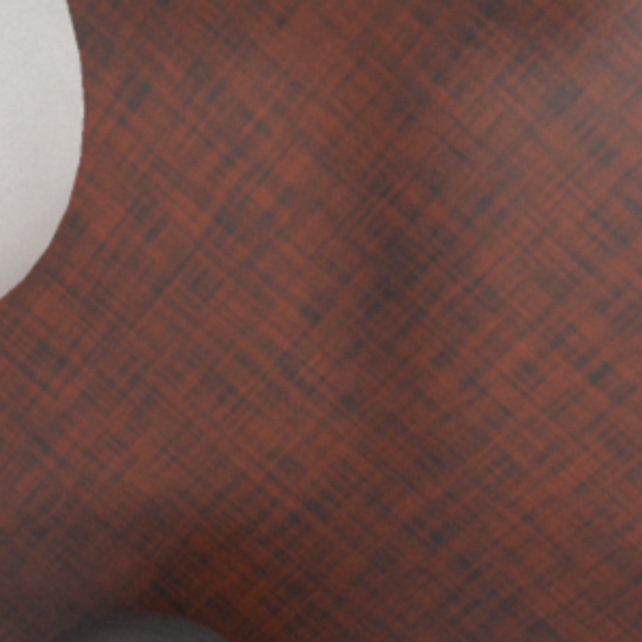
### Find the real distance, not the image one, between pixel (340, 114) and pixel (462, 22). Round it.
roughly 2 cm

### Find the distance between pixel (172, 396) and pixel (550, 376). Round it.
roughly 6 cm

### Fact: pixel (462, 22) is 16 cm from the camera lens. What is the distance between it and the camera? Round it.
16 cm

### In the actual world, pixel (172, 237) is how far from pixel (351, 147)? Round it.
roughly 3 cm

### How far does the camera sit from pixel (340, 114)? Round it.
roughly 17 cm

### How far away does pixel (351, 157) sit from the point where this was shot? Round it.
roughly 17 cm

